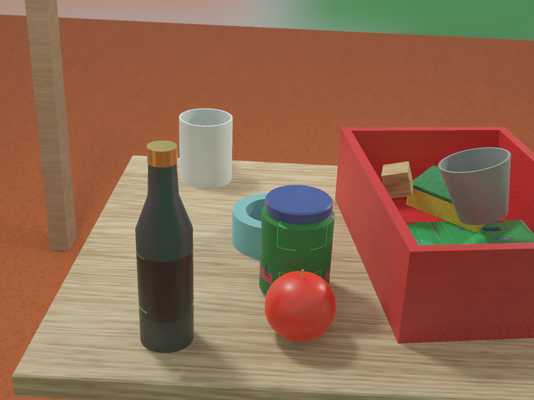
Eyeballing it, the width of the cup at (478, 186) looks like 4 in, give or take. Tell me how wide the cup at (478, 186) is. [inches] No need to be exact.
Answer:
3 in
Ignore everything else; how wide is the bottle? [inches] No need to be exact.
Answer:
2 in
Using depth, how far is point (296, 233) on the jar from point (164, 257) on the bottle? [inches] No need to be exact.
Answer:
7 in
